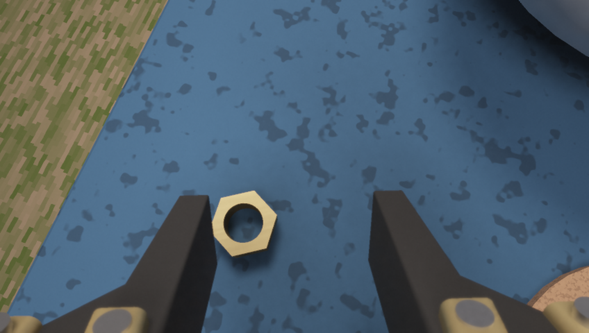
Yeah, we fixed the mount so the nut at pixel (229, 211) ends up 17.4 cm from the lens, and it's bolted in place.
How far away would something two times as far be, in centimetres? 34.8 centimetres.
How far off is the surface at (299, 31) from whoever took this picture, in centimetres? About 21 centimetres.
